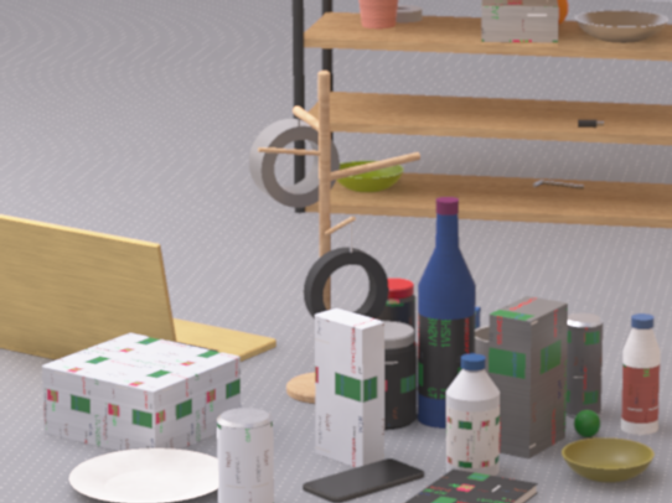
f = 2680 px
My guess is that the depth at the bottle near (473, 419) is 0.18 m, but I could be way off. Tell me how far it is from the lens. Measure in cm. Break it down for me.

Real span: about 14.6 cm
Edge pixels: (473, 354), (473, 471)
Apparent span = 471 - 354 = 117 px
Distance = focal length * real span / apparent span = 2680 * 14.6 / 117 = 334.4 cm
